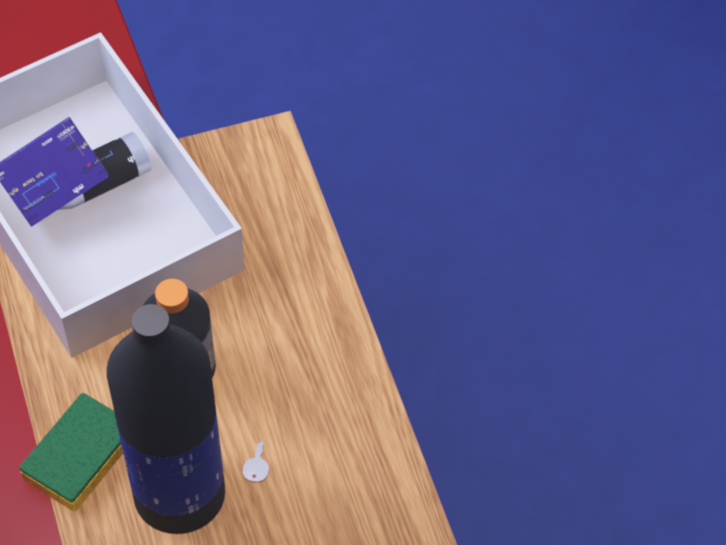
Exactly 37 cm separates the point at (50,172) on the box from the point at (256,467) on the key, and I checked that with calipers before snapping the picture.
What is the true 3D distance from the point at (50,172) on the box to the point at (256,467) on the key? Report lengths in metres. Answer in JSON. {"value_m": 0.37}
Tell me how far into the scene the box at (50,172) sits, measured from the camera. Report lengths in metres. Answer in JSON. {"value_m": 1.8}
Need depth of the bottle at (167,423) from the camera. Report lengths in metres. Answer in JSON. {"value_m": 1.49}
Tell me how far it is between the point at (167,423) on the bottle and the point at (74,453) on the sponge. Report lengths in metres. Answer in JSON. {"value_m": 0.23}
